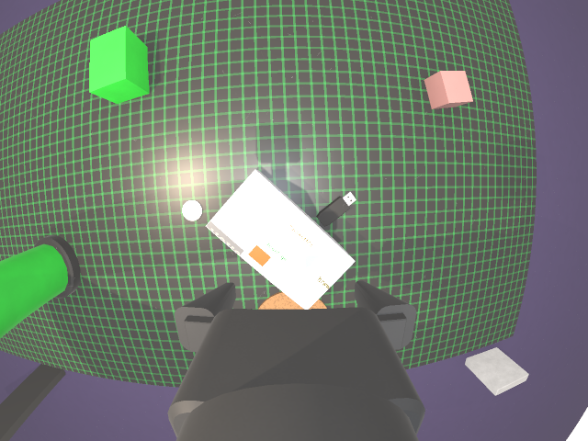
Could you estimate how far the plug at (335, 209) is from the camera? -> Approximately 0.312 meters.
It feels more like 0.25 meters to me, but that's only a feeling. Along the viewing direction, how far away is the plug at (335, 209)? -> Approximately 0.312 meters.
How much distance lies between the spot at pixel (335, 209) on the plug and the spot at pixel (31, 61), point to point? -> Approximately 0.511 meters.
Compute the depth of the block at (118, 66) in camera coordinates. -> Approximately 0.22 meters.
